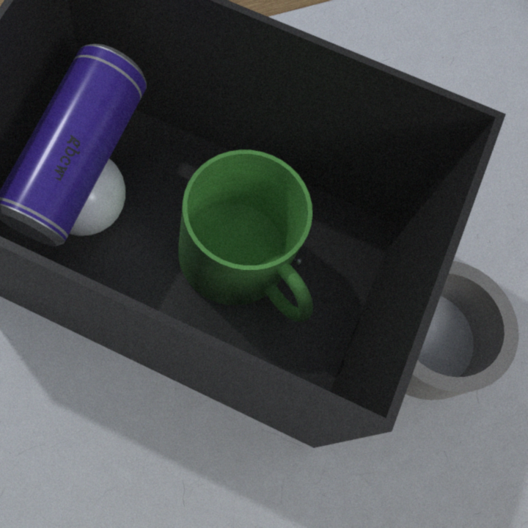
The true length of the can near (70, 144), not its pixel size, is 13.8 centimeters.
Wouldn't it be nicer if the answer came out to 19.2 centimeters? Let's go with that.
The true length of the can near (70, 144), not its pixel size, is 13.8 centimeters.
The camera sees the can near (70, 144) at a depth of 42.6 centimeters.
